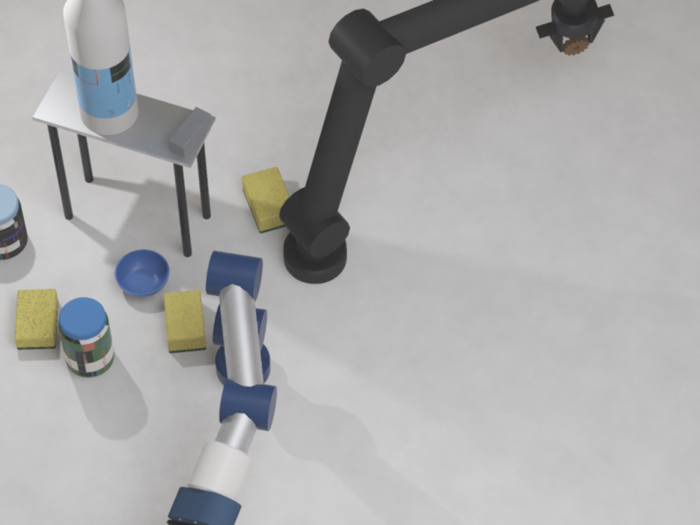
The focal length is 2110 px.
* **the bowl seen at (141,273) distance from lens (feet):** 11
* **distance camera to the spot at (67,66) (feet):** 12
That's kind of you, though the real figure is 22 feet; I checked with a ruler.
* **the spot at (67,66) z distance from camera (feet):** 22
